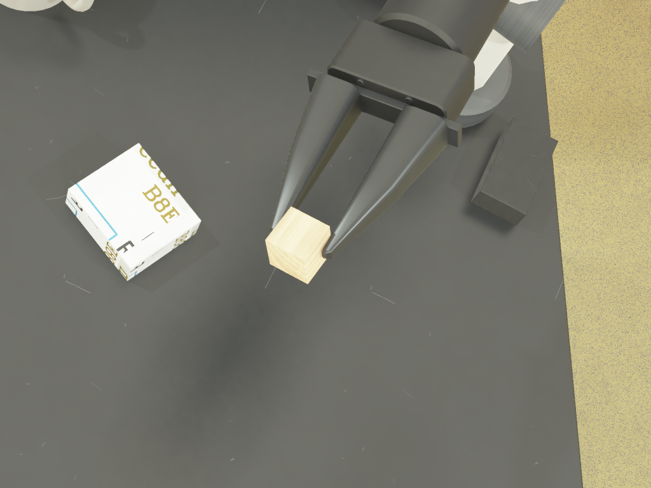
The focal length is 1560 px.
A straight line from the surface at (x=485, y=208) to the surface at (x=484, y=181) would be 28 millimetres long.
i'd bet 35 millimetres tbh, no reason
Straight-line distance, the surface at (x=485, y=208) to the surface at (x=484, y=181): 28 millimetres.
